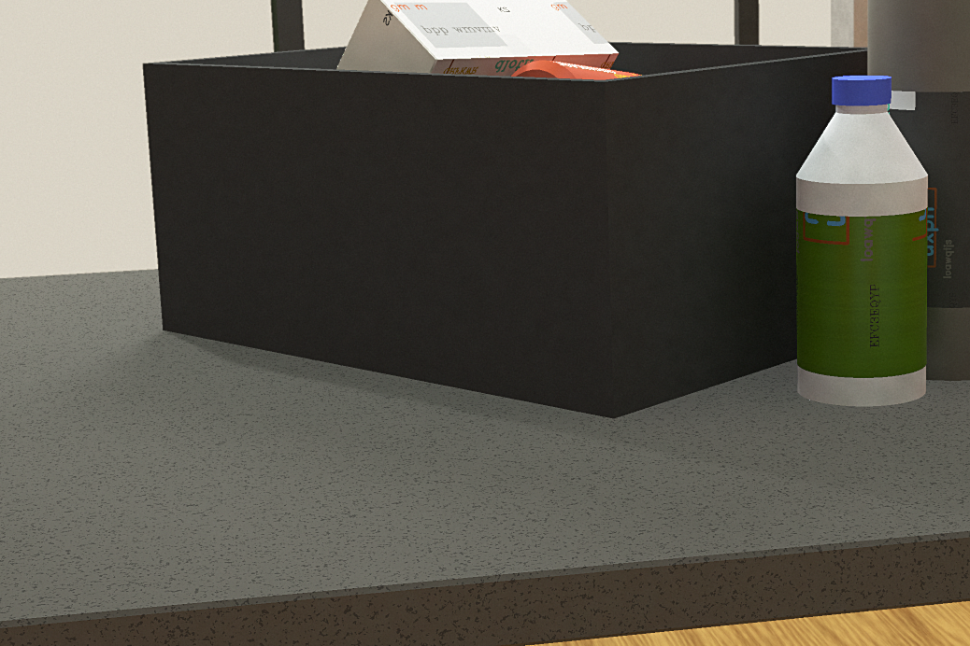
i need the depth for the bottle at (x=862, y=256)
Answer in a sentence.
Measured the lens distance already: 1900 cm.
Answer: That 1900 cm doesn't fit this picture. I'd estimate 92.5 cm.
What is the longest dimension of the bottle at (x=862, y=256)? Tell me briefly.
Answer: About 16.7 cm, I think.
